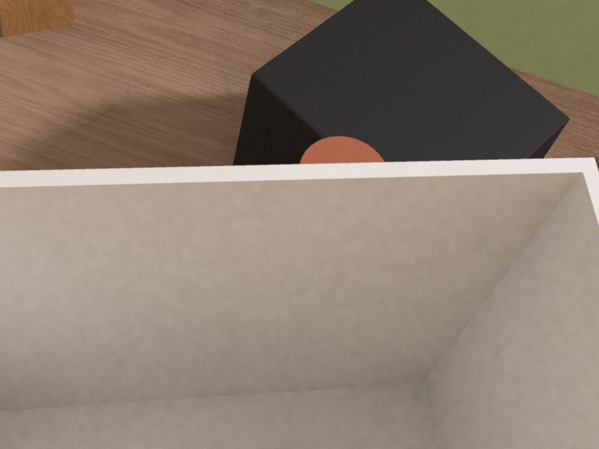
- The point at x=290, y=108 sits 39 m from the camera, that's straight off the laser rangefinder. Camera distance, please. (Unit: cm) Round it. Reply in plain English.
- About 39 cm, going by the photo. Is 39 m a typo?
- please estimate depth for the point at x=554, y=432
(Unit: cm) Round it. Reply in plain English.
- 32 cm, roughly.
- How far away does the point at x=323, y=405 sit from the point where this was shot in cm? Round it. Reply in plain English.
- Maybe 42 cm.
